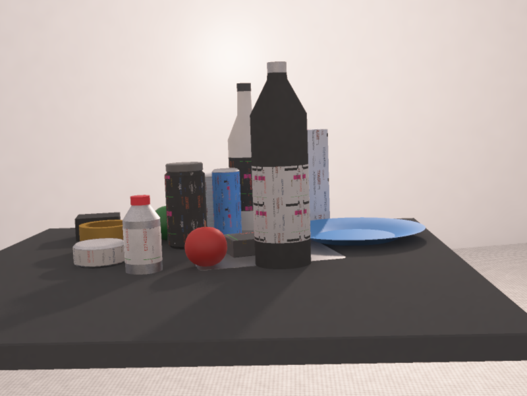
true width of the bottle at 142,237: 55mm.
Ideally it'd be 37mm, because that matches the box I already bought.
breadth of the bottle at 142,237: 55mm.
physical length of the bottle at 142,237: 120mm.
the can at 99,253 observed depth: 1081mm.
